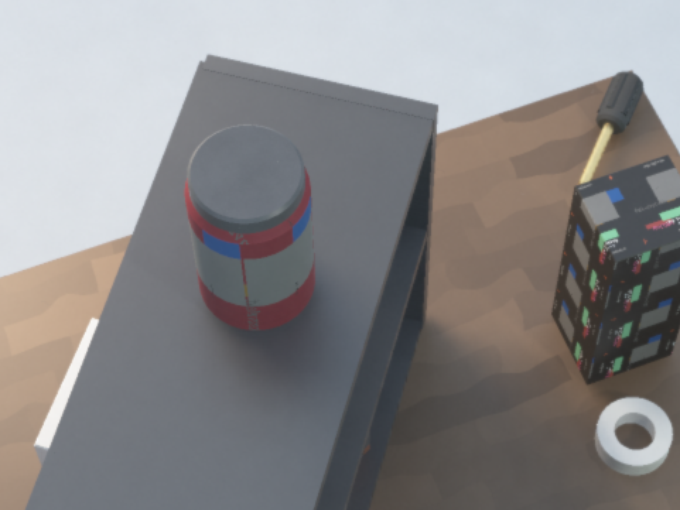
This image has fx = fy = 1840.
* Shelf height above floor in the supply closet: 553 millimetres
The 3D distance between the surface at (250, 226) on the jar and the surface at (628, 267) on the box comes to 368 millimetres.
